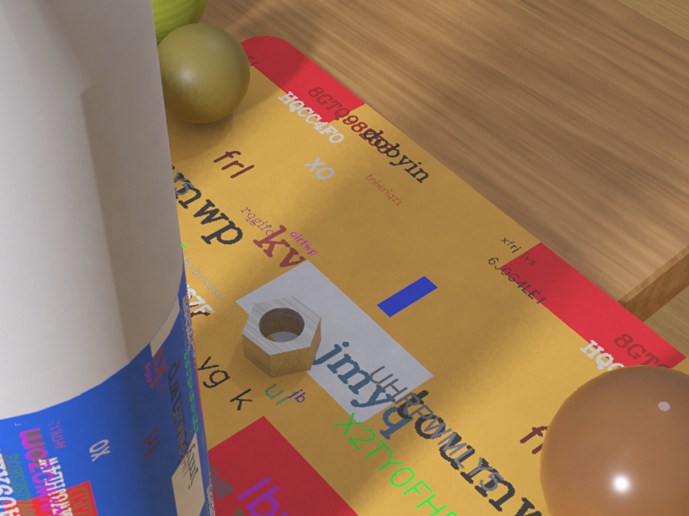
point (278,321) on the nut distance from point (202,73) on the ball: 5 inches
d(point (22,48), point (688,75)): 17 inches
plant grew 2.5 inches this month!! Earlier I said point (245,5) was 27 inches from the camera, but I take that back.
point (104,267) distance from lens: 11 inches
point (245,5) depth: 26 inches
